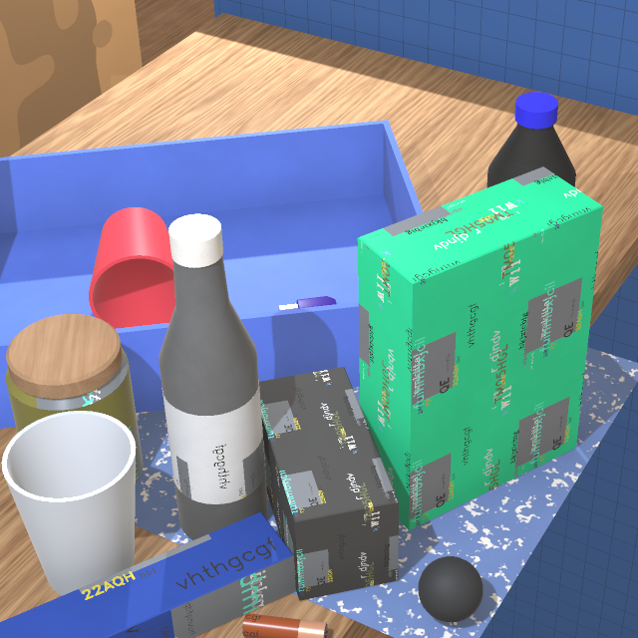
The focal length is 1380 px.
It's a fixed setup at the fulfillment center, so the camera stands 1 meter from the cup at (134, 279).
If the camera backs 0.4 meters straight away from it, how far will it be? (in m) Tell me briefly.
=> Going by the figure you gave, it's 1.4 meters.
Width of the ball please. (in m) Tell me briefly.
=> Measured across, the ball comes to 0.035 meters.
